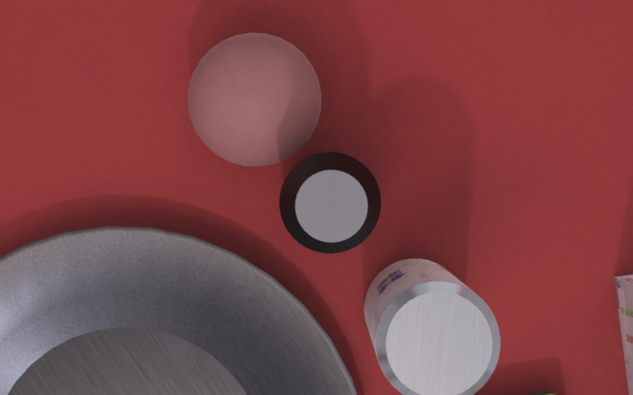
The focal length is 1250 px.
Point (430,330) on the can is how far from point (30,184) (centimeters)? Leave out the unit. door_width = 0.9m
24.7

